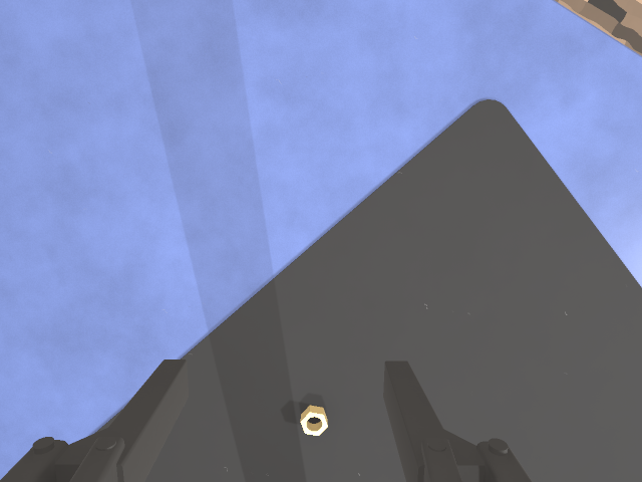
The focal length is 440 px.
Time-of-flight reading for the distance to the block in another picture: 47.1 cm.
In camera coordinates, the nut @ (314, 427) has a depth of 35.2 cm.
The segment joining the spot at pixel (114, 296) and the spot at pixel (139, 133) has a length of 12.5 cm.
